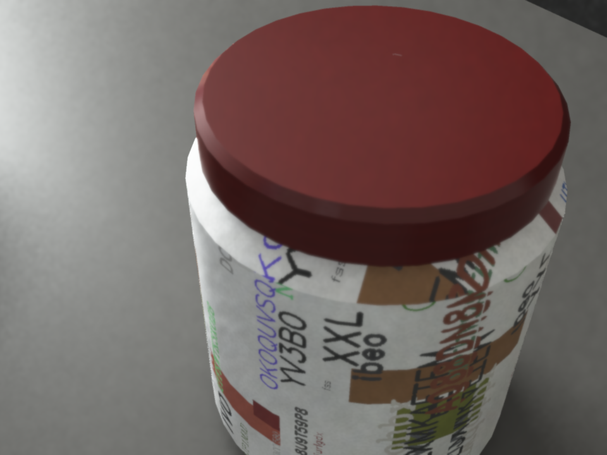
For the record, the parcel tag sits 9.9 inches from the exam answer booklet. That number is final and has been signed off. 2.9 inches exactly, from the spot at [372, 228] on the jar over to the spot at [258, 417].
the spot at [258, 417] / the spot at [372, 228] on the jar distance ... 2.9 inches
